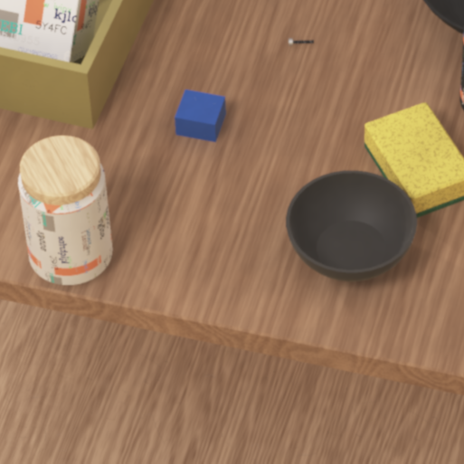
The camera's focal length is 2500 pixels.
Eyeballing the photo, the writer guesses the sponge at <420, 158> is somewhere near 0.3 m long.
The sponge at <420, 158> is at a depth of 2.21 m.
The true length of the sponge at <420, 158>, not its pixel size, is 0.1 m.
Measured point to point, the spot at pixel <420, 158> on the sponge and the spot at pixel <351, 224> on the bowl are 0.09 m apart.
